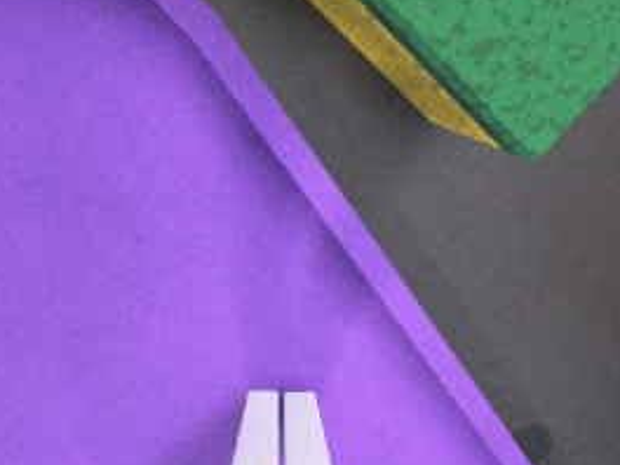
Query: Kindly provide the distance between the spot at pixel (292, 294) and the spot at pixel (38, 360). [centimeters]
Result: 4.1
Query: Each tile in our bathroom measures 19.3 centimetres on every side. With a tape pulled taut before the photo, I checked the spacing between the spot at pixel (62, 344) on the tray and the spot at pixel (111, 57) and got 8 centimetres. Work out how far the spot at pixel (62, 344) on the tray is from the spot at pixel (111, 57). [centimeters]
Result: 8
